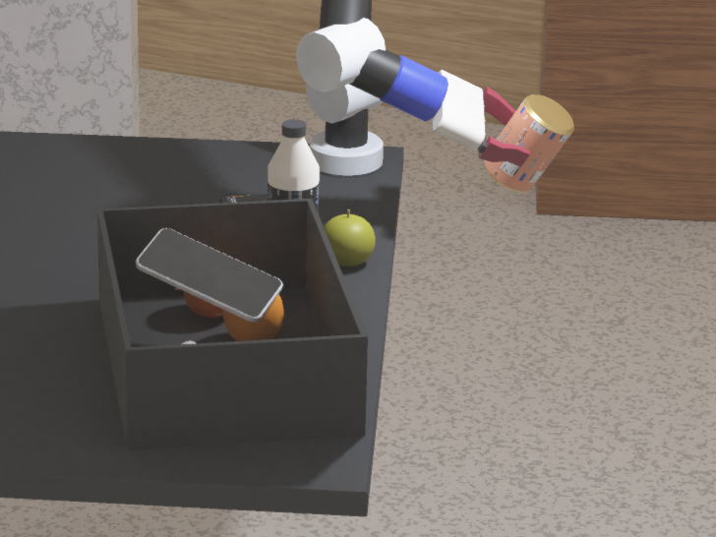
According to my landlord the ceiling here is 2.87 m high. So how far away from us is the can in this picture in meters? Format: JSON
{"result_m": 3.12}
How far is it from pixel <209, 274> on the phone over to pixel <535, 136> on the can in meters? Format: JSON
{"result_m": 0.52}
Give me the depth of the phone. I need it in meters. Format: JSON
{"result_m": 2.84}
